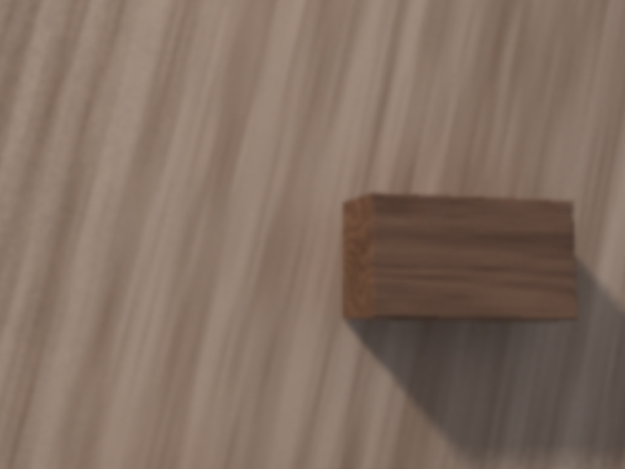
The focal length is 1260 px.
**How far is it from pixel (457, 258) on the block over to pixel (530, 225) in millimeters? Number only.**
21

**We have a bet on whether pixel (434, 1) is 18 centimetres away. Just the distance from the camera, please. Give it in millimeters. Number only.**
339

